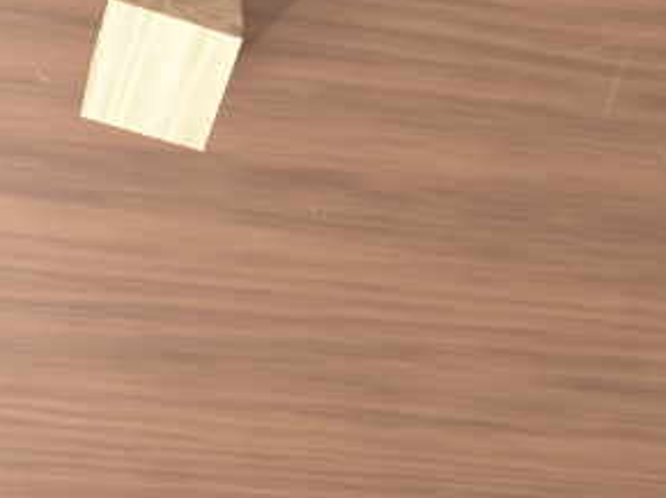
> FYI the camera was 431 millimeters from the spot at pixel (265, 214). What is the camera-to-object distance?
431 millimeters
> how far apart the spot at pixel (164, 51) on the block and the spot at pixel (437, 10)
roughly 100 millimeters
